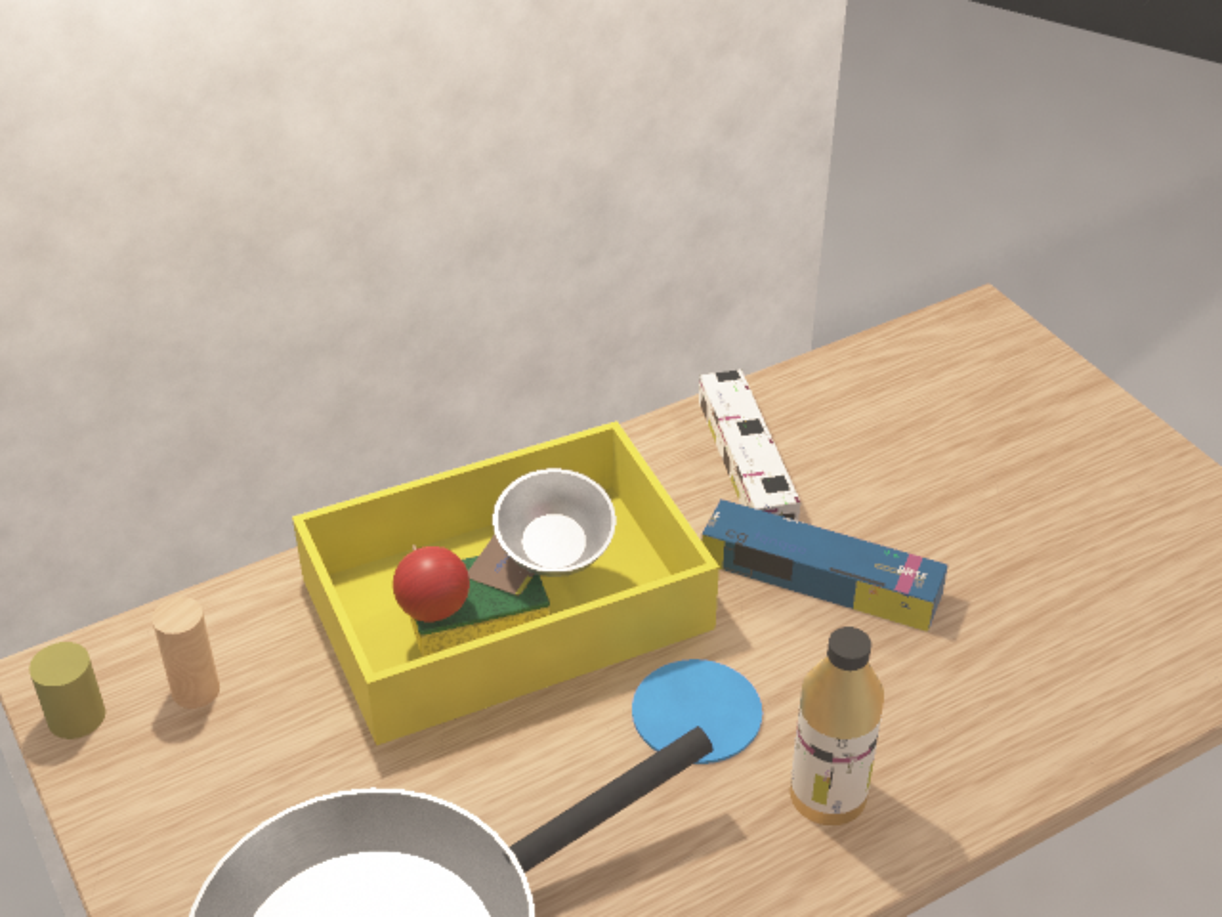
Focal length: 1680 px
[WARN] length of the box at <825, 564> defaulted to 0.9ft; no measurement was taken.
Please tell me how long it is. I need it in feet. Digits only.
0.7
